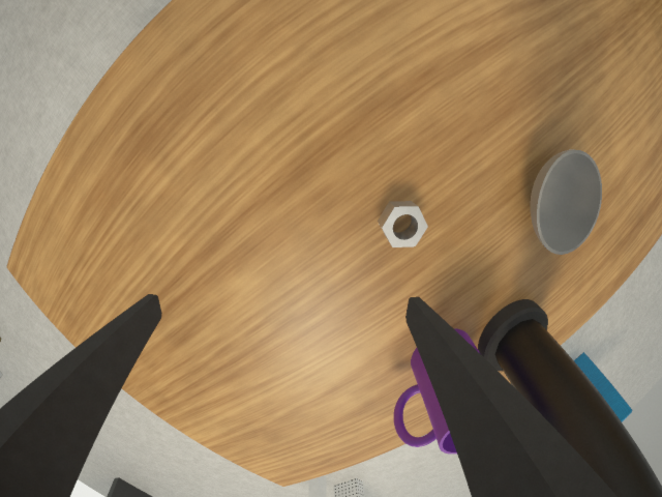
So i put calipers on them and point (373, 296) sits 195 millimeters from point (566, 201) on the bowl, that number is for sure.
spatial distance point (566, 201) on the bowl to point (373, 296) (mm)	195
